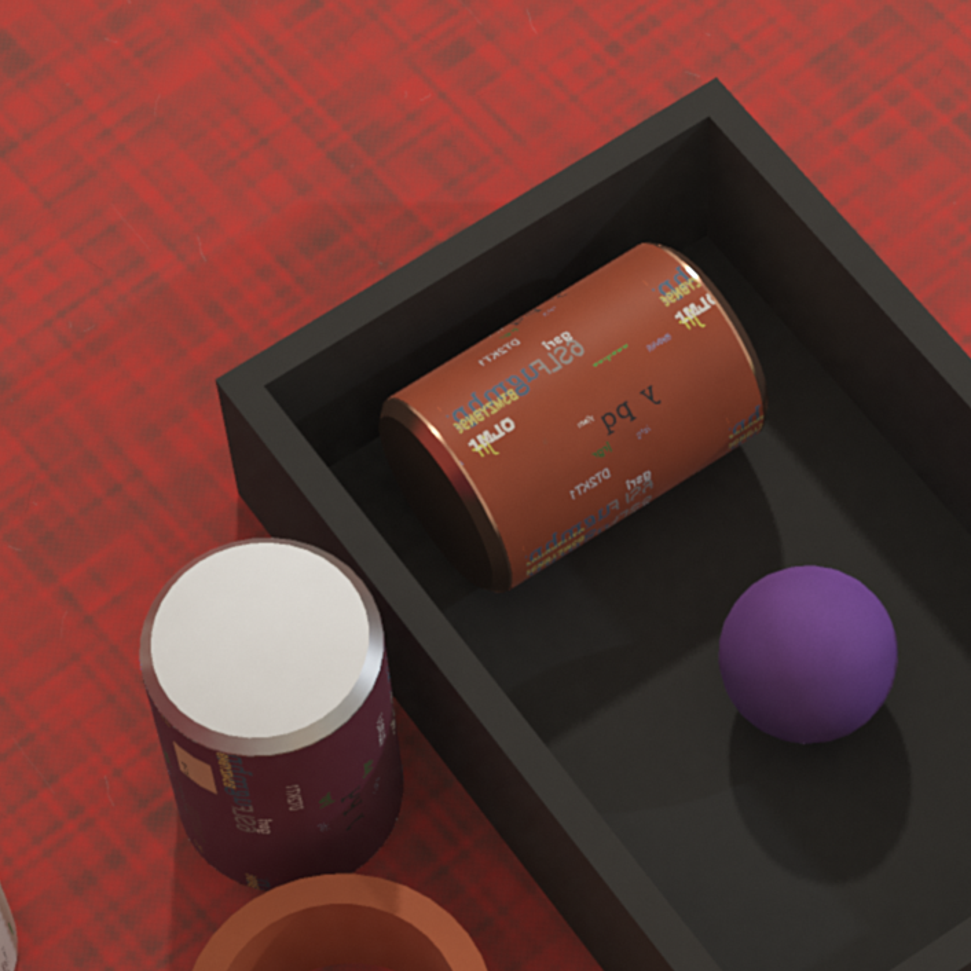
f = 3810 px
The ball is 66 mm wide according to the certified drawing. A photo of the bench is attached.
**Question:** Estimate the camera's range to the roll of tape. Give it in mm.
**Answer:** 1418

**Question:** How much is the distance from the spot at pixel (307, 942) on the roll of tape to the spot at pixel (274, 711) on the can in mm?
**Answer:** 113

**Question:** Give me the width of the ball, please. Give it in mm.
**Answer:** 66

